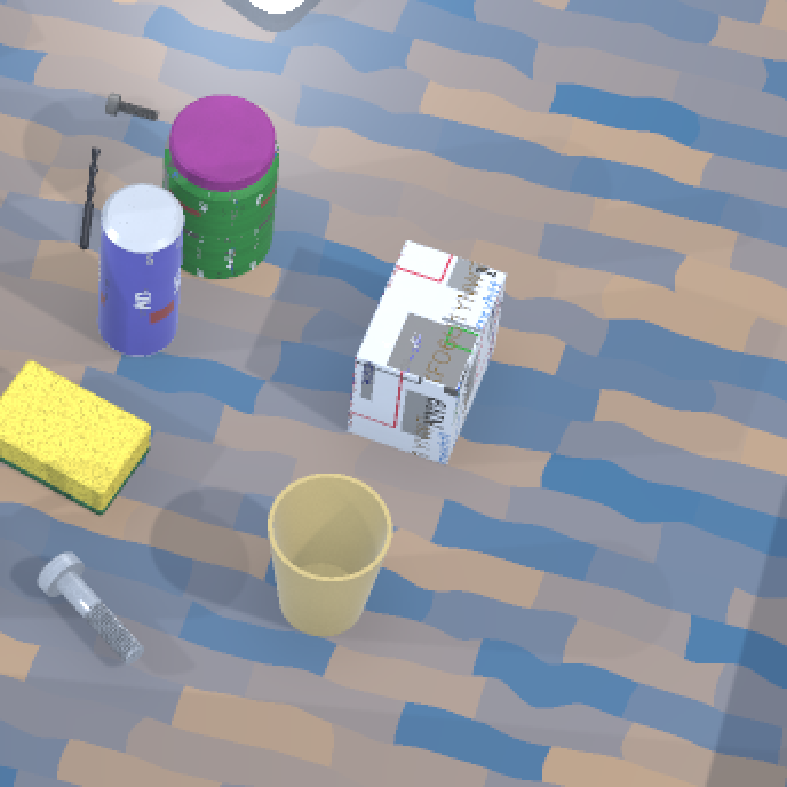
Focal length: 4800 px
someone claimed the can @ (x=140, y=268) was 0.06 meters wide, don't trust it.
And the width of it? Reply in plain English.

Just about 0.05 meters.

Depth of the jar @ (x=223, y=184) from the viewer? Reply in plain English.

It's 3.11 meters away.

